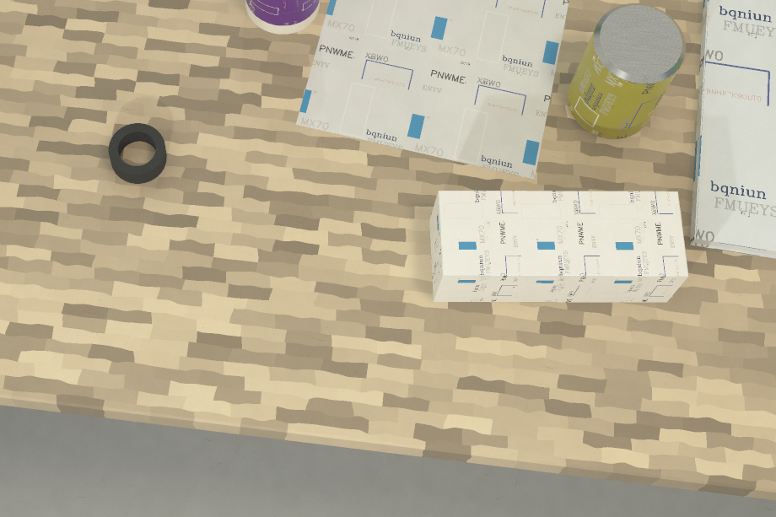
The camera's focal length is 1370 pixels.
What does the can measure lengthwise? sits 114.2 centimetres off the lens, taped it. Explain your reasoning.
Distance: about 114.2 cm, as given
Endpoints: (590, 131), (658, 9)
Apparent size = sqrt((658 - 590)^2 + (131 - 9)^2) = 140 px
True size = distance * apparent size / focal length = 114.2 * 140 / 1370 = 11.7 cm
